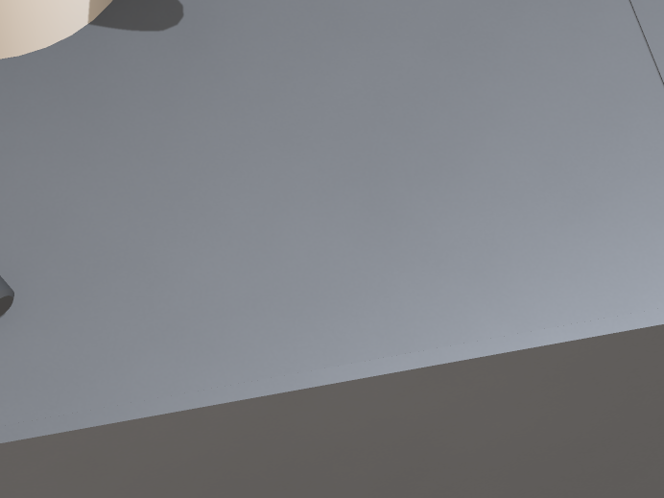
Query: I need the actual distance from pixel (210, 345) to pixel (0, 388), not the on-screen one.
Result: Roughly 4.5 centimetres
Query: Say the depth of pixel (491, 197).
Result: Roughly 60.7 centimetres
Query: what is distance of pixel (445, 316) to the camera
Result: Roughly 58.8 centimetres
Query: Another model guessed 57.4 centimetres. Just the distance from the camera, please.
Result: Roughly 58.8 centimetres
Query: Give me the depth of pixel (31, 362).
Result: Roughly 57.4 centimetres
